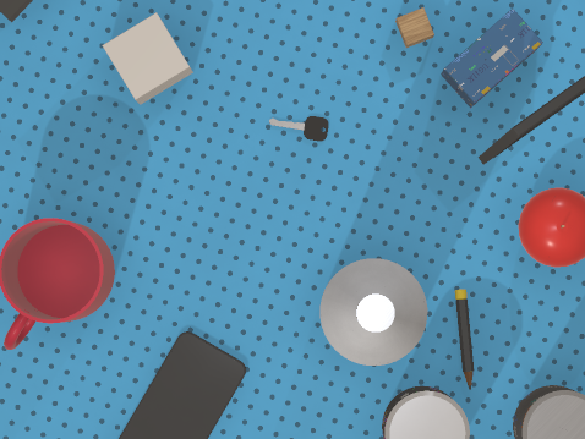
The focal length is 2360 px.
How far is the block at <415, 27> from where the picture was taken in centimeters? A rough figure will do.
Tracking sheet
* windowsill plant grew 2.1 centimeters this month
214 centimeters
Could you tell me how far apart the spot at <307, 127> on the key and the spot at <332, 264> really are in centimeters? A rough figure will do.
13 centimeters
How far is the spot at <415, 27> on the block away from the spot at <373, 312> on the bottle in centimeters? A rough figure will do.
38 centimeters
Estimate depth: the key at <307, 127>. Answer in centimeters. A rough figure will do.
216 centimeters
